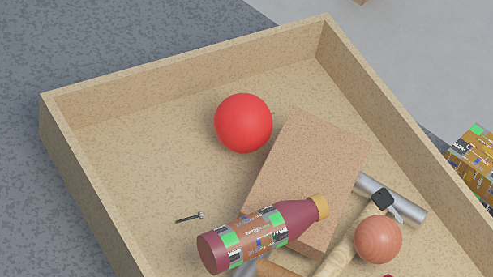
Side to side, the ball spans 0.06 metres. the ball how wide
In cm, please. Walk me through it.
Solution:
Real size = 6.0 cm (given)
So the width is 6.0 cm.
